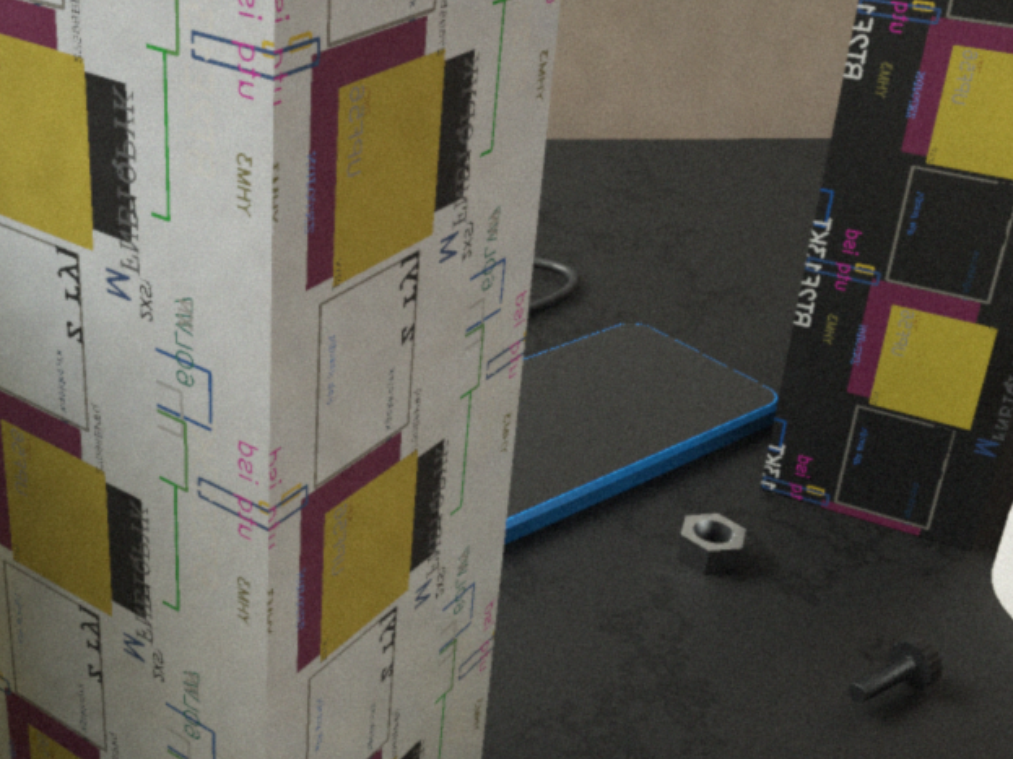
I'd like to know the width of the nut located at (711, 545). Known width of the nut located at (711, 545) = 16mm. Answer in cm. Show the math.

Physical span = 1.6 cm (as stated)
So the width is 1.6 cm.
